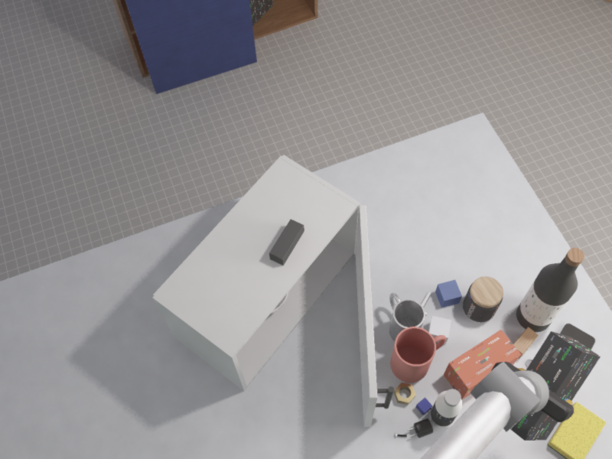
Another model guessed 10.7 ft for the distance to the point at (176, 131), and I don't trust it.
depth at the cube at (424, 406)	4.8 ft
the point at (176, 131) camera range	8.5 ft
